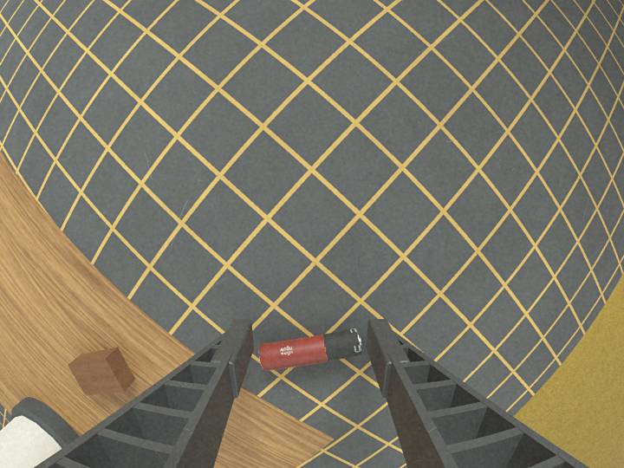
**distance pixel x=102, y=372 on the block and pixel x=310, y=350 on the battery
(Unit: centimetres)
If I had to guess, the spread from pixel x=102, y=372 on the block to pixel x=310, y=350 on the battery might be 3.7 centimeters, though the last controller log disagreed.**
12.6 centimeters.

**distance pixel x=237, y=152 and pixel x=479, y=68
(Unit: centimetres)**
13.8 centimeters.

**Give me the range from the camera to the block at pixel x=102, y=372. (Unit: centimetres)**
13.9 centimeters.

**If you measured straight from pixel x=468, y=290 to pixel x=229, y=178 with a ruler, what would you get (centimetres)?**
13.9 centimeters.

